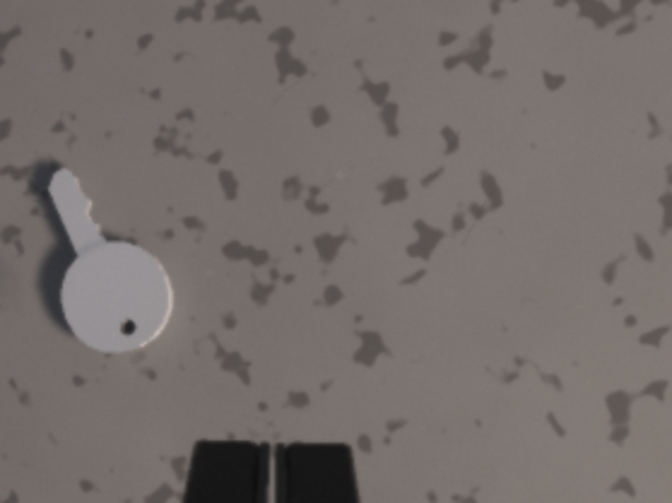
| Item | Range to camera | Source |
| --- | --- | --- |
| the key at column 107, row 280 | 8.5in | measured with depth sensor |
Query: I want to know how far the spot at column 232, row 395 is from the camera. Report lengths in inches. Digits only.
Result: 8.5
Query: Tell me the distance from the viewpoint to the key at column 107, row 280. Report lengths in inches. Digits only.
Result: 8.5
